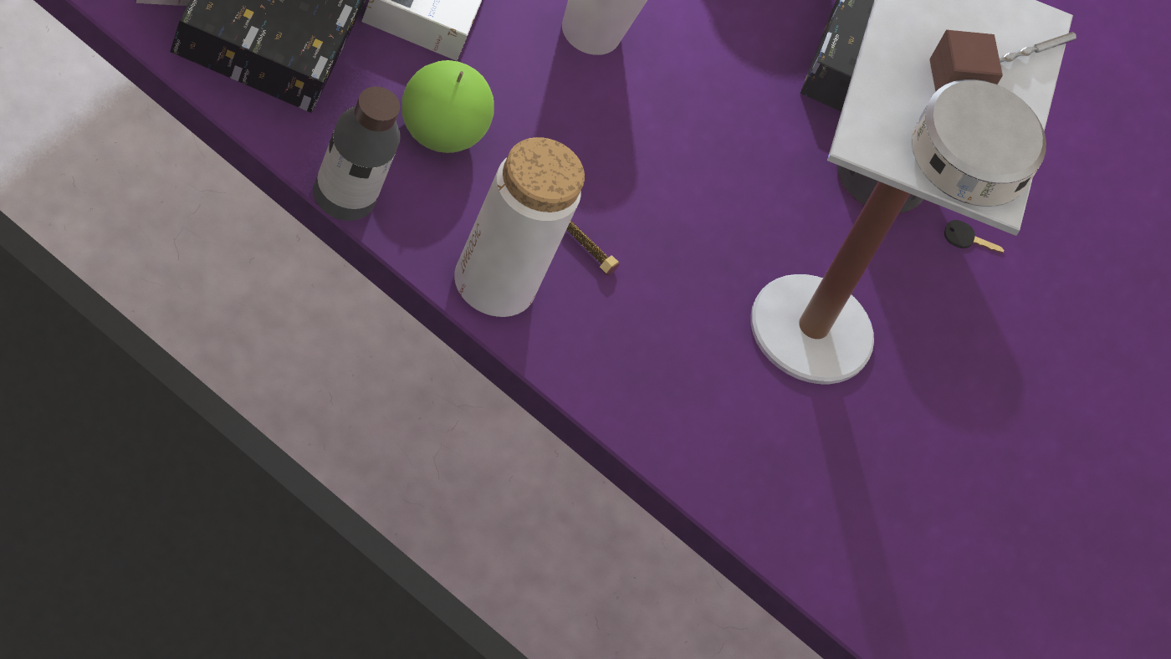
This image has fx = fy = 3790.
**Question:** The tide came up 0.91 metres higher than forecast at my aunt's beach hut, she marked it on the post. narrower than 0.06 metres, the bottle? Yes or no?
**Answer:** yes

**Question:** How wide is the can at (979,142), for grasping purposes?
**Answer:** 0.08 metres

